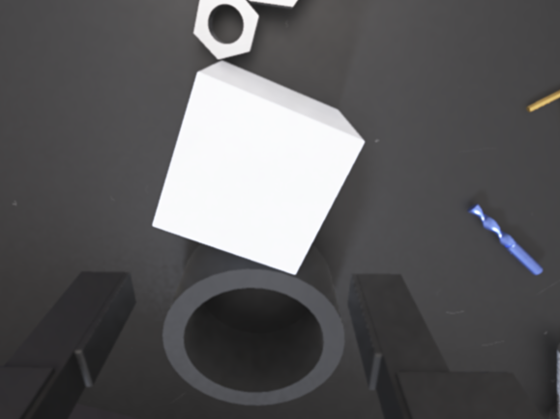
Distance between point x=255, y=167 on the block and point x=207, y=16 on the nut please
0.076 m.

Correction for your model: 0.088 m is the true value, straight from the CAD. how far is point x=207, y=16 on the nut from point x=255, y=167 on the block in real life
0.088 m.

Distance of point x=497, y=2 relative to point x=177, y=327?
0.258 m.

